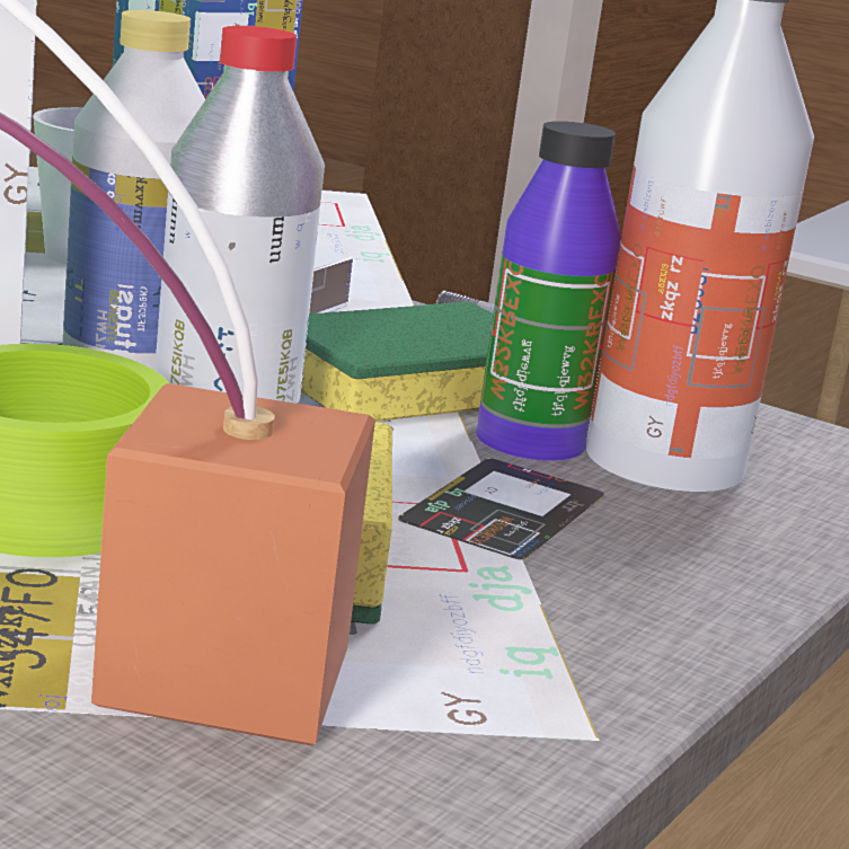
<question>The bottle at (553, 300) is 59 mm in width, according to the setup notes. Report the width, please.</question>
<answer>Width-wise, the bottle at (553, 300) comes in at 59 mm.</answer>
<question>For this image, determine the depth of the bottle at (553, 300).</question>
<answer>The camera is separated from the bottle at (553, 300) by 903 mm.</answer>
